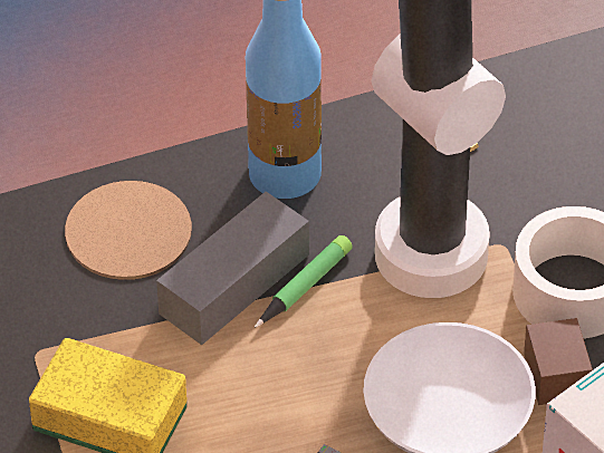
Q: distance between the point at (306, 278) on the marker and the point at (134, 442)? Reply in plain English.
Straight-line distance, the point at (306, 278) on the marker to the point at (134, 442): 0.21 m.
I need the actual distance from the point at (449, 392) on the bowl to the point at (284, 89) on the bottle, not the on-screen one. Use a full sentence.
The distance from the point at (449, 392) on the bowl to the point at (284, 89) on the bottle is 0.27 m.
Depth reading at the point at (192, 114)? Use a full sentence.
The depth at the point at (192, 114) is 3.61 m.
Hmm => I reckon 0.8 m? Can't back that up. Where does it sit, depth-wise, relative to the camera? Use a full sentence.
Along the camera's viewing axis, the point at (192, 114) is 3.61 m out.
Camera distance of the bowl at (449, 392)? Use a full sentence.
The bowl at (449, 392) sits 2.24 m from the camera.
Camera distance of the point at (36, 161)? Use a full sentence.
In camera coordinates, the point at (36, 161) has a depth of 3.57 m.
